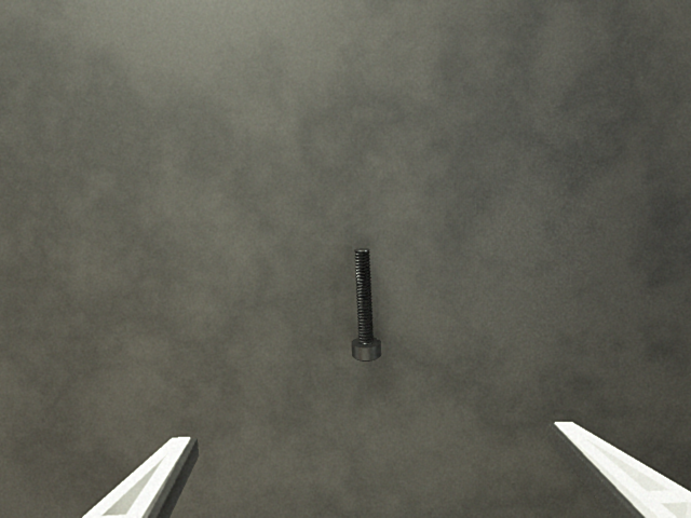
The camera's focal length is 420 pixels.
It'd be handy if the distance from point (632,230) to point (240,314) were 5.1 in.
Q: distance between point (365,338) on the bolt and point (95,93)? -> about 7 in
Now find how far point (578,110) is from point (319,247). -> about 5.6 in
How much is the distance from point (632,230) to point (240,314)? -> about 8.1 in
